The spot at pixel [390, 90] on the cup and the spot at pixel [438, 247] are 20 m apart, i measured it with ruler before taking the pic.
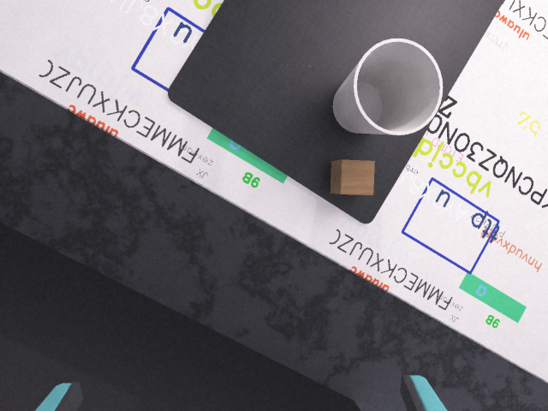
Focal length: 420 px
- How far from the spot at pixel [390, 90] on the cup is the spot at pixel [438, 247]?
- About 20.4 cm, going by the photo. Is 20 m a typo?
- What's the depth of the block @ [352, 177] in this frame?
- 45.8 cm
